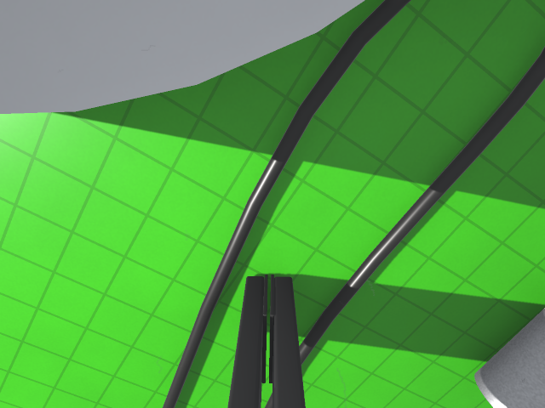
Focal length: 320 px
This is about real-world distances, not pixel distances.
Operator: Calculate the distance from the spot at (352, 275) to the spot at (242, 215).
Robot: ~4.1 centimeters
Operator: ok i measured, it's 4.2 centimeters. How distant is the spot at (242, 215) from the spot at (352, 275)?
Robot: 4.2 centimeters
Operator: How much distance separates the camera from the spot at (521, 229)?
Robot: ~10.2 centimeters
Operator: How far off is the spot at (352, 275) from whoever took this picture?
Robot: ~10.4 centimeters
